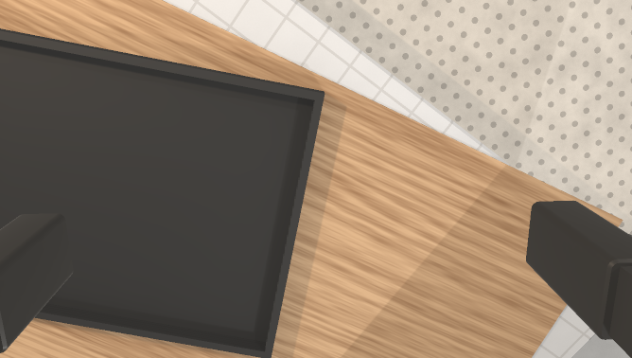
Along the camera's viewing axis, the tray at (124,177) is 36 cm out.
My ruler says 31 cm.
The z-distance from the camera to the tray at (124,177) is 31 cm.
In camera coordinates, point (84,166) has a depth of 31 cm.
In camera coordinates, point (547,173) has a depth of 93 cm.
